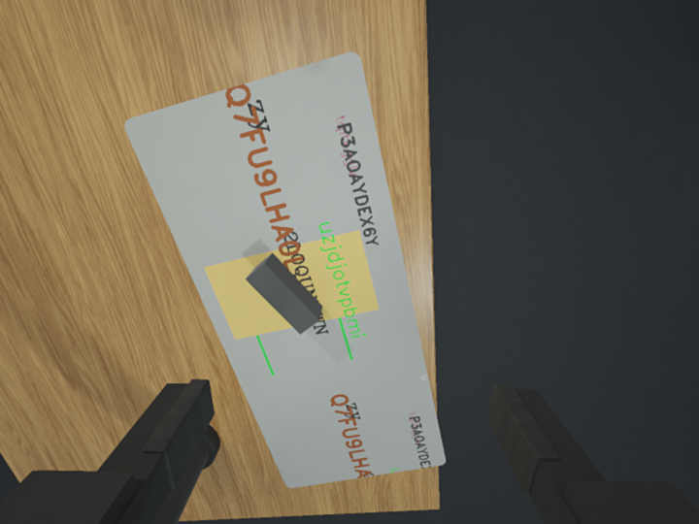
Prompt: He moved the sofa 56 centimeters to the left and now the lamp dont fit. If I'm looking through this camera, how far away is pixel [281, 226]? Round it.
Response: Roughly 38 centimeters.

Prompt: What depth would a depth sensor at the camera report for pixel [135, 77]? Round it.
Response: Roughly 33 centimeters.

